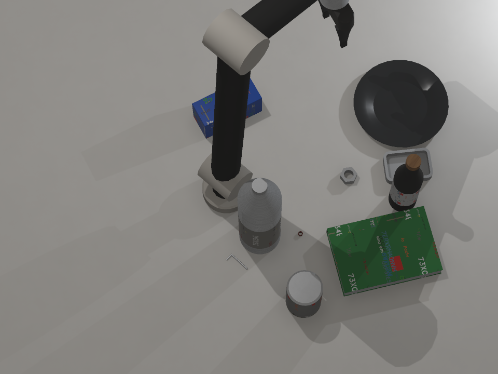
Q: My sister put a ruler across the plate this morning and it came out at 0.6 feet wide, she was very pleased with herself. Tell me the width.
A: 0.6 feet
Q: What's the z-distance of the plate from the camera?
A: 8.6 feet
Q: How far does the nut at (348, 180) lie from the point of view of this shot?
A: 8.4 feet
